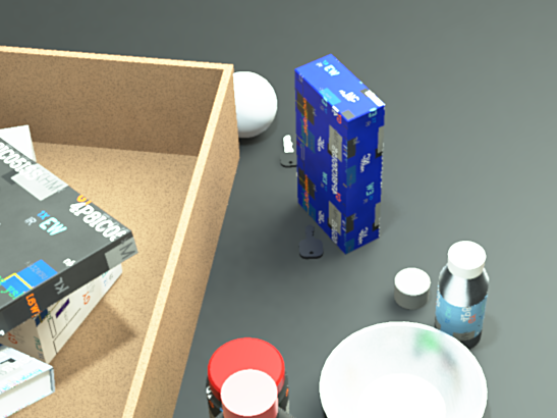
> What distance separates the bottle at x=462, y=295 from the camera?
around 1.01 m
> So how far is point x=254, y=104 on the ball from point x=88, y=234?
around 0.291 m
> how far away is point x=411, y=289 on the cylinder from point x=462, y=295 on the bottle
around 0.082 m
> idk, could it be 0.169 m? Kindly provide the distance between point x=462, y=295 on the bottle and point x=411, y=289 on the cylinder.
around 0.082 m
